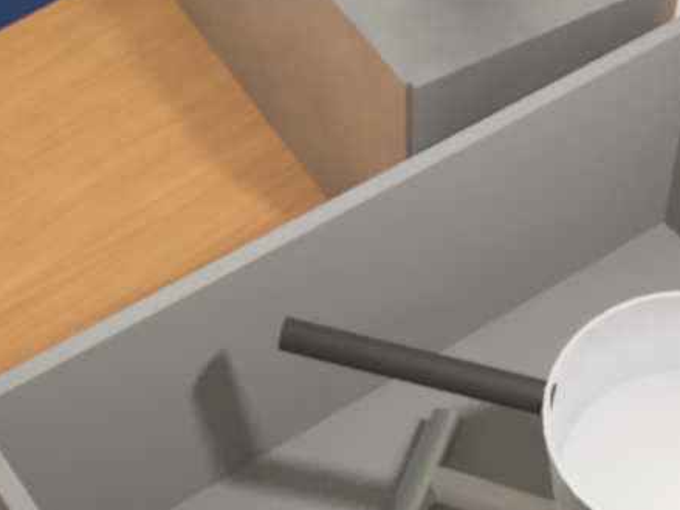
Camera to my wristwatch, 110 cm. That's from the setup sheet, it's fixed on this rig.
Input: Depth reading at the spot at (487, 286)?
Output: 121.2 cm.
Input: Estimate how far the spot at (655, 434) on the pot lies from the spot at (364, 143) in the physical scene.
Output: 31.9 cm.
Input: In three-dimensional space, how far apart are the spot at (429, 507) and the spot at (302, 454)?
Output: 10.9 cm.
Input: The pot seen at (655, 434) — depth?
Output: 104.6 cm.
